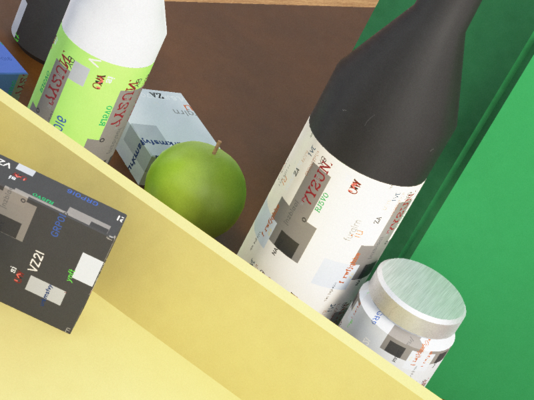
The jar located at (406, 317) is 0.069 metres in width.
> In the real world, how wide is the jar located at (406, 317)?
It's 0.069 metres.
